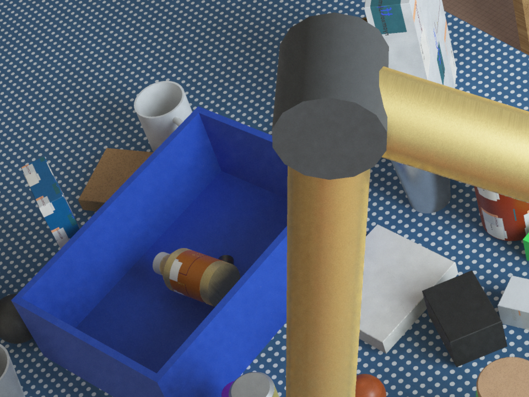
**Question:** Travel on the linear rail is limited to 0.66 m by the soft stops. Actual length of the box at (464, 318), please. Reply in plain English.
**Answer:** It's about 0.1 m long.

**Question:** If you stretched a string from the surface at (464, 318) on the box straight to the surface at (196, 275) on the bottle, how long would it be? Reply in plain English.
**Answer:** ~0.35 m

